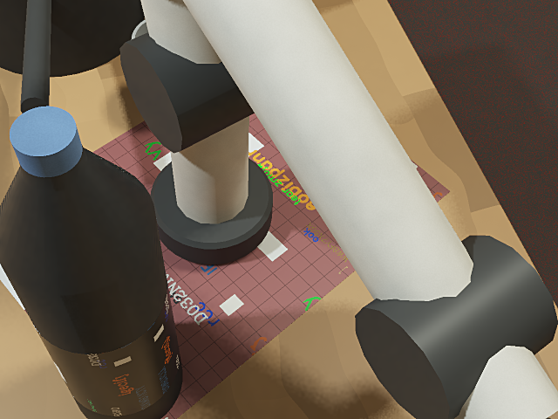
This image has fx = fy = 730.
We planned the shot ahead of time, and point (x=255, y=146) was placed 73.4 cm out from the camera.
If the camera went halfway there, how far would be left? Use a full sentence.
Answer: That would be 36.7 cm.
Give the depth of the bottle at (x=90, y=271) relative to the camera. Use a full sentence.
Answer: The distance between the lens and the bottle at (x=90, y=271) is 37.3 cm.
